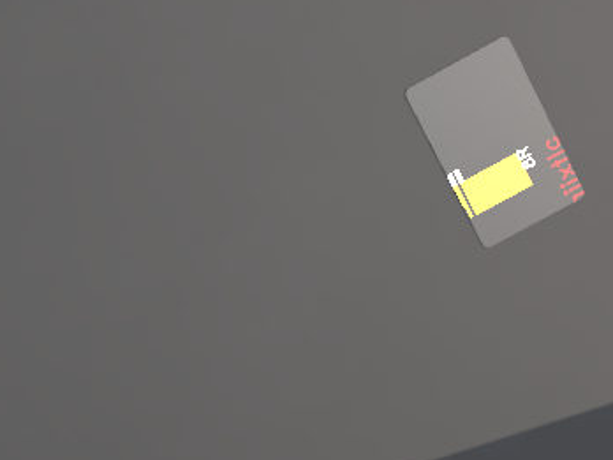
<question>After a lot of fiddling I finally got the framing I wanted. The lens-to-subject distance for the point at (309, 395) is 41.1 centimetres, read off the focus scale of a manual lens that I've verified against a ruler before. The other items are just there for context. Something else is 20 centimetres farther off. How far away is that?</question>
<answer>61.1 centimetres</answer>
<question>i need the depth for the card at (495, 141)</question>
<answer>39.3 centimetres</answer>
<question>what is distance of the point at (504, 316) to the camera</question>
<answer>41 centimetres</answer>
